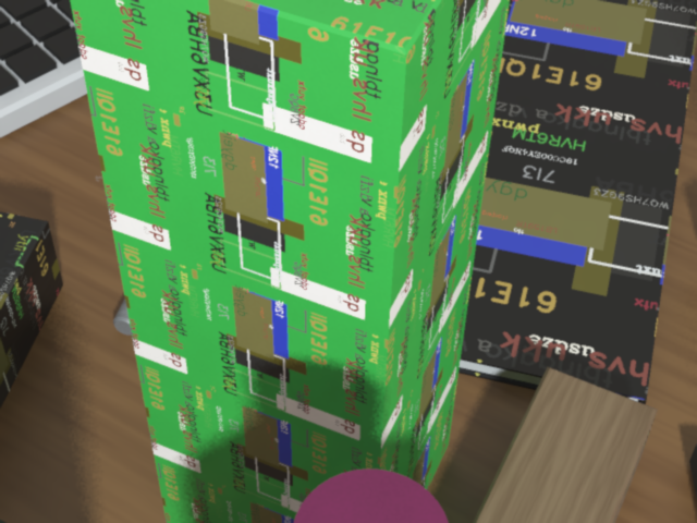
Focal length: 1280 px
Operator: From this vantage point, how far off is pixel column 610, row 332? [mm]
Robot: Its depth is about 471 mm.
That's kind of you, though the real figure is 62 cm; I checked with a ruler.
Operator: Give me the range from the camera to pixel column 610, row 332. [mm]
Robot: The stated value is 620 mm.
